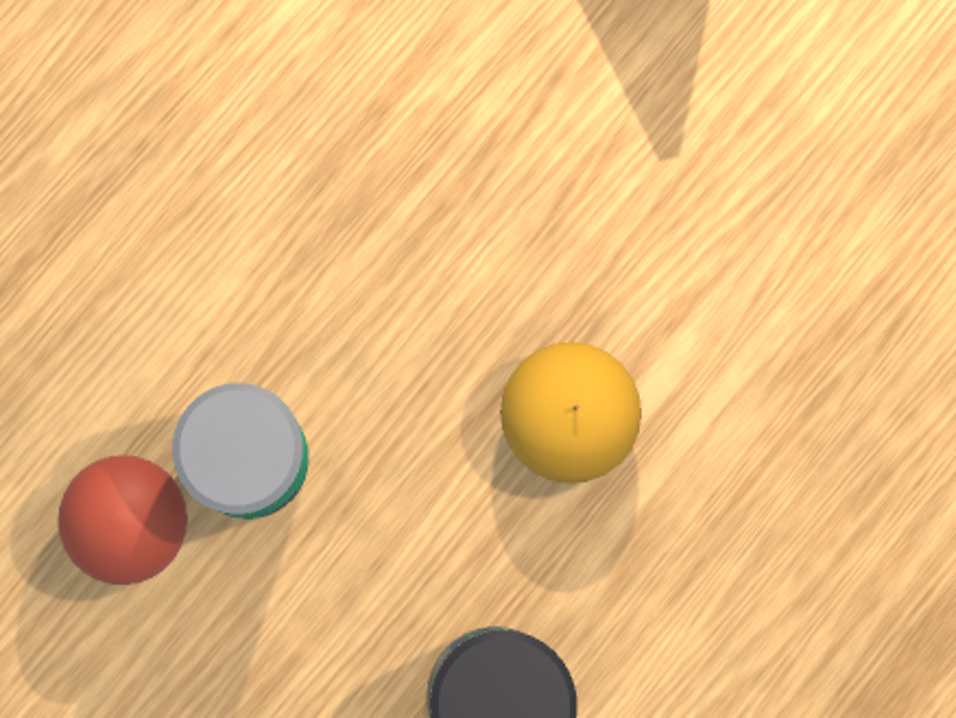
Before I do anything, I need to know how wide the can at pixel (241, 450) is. 0.07m.
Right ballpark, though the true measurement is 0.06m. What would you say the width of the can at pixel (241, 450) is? 0.06m.
